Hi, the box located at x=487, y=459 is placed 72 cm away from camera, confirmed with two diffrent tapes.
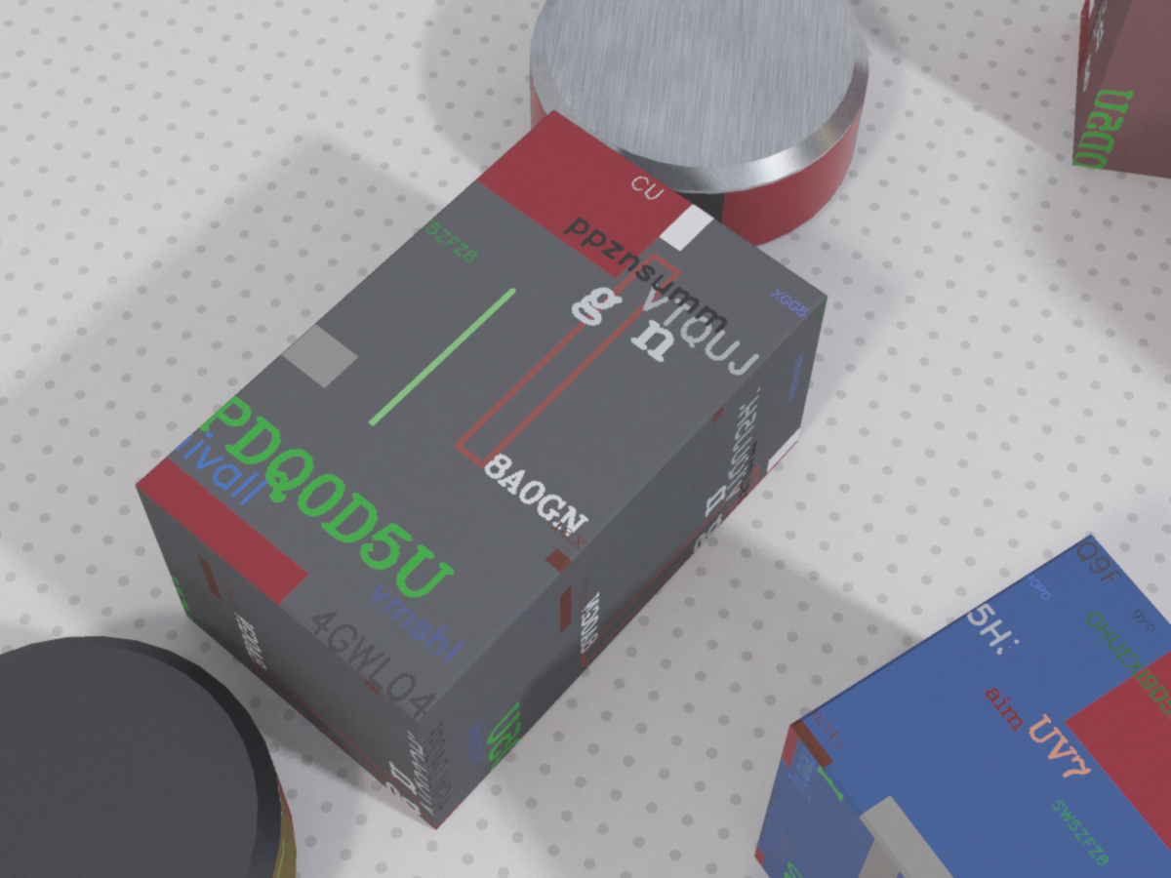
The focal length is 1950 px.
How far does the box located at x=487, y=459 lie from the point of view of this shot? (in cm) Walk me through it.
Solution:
Distance = 72.0 cm (from the question)
There's nothing to calculate: the depth is 72.0 cm.
